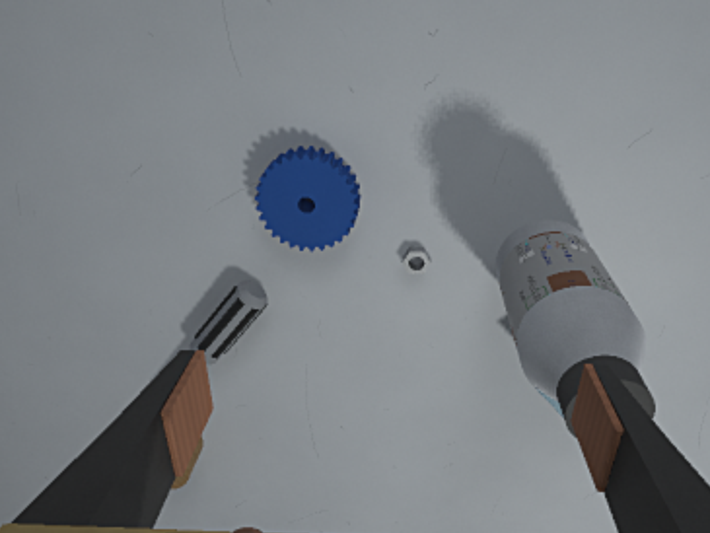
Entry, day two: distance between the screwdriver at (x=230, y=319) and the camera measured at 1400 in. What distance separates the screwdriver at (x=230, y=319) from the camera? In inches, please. It looks closer to 11.3 in, so I'd double-check that 1400 in.
